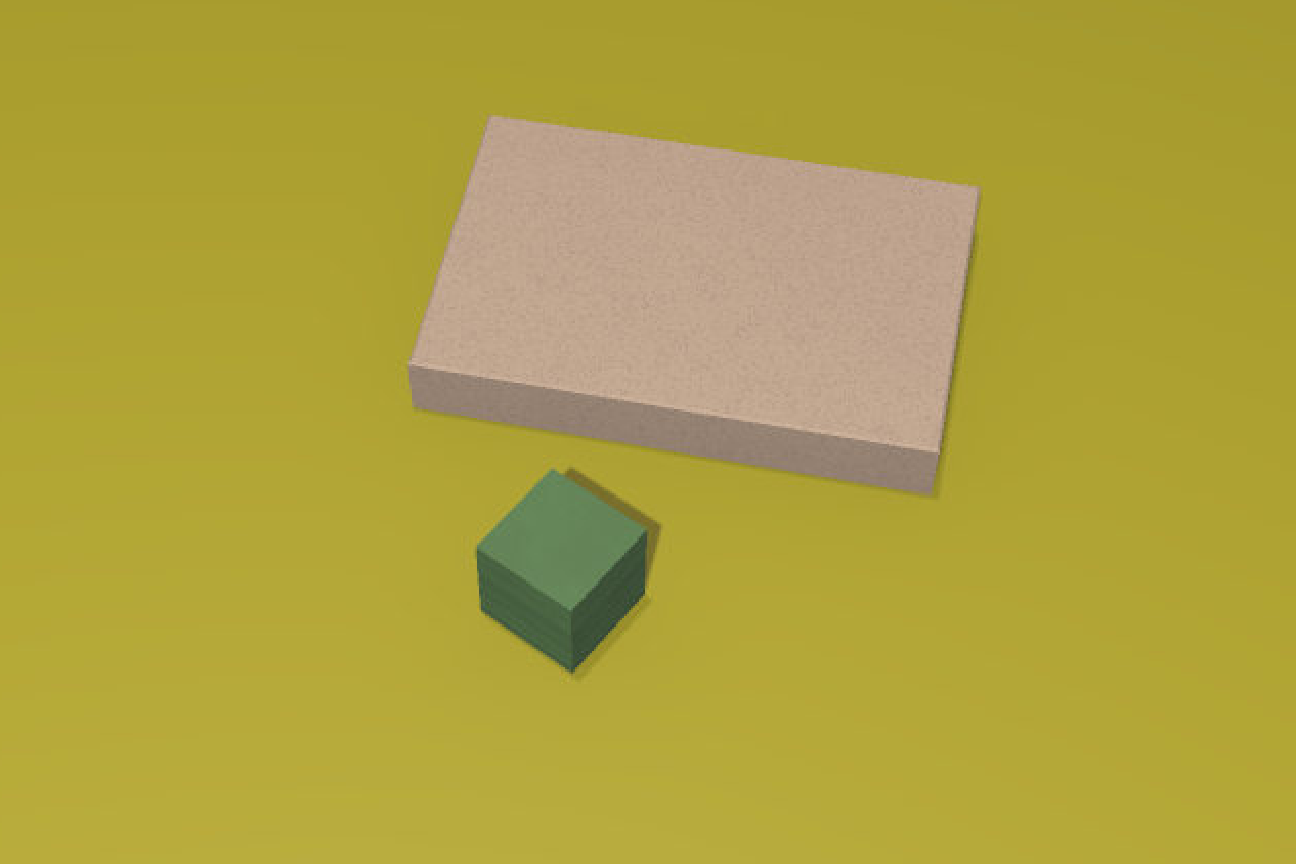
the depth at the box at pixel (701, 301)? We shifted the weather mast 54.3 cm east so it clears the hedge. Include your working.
True size ~ 14.8 cm
Opposite edges: (445, 256), (955, 341)
Apparent size = sqrt((955 - 445)**2 + (341 - 256)**2) = 517 px
Focal length ~ 2230 px
Distance from the camera = focal length * true size / apparent size = 2230 * 14.8 / 517 = 63.8 cm
